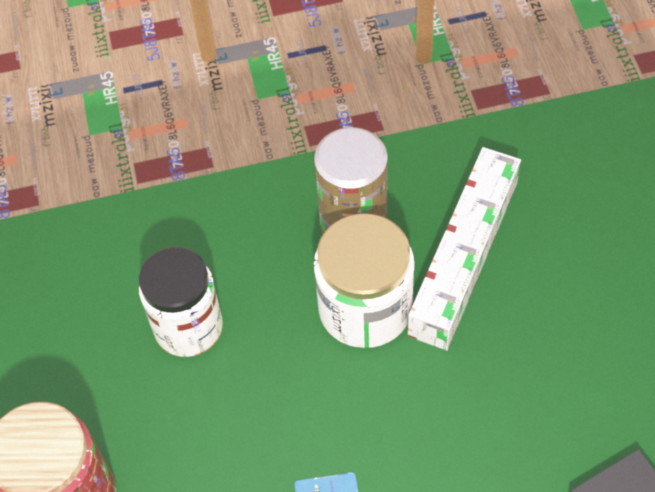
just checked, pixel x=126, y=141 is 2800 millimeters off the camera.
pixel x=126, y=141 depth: 2800 millimeters.
